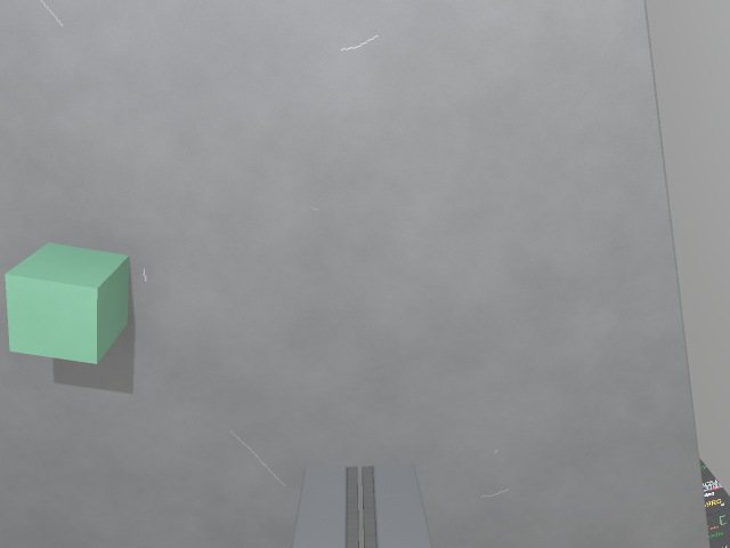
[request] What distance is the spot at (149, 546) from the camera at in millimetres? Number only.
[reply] 456
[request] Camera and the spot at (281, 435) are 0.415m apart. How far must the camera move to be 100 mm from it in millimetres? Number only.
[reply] 315
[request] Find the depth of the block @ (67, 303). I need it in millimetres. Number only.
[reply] 319
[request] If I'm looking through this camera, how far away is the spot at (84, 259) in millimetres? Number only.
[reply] 344
